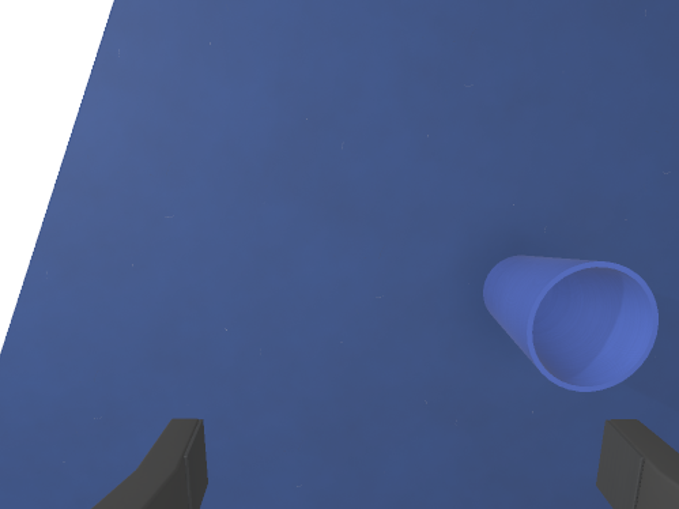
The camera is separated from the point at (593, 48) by 35.4 centimetres.
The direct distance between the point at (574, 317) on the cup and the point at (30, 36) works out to 98.2 centimetres.
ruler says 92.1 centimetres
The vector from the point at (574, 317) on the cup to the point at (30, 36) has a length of 92.1 centimetres.
